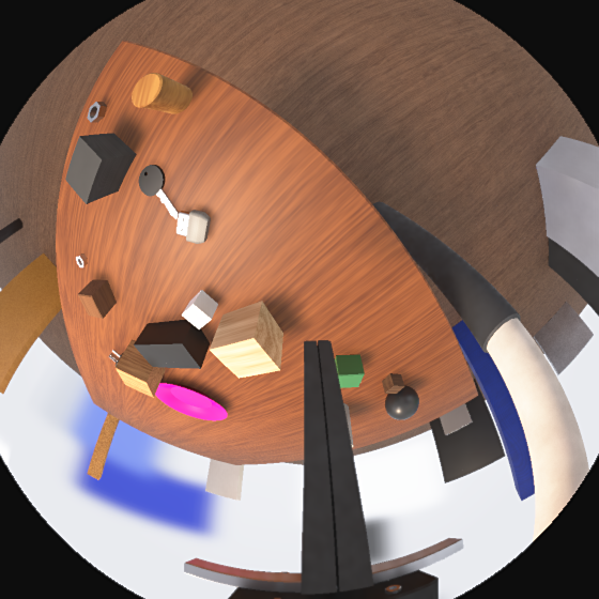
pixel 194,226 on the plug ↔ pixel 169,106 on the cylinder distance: 4in
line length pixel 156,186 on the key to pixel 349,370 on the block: 11in
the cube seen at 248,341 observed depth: 7in
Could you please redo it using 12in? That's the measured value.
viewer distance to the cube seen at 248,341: 12in
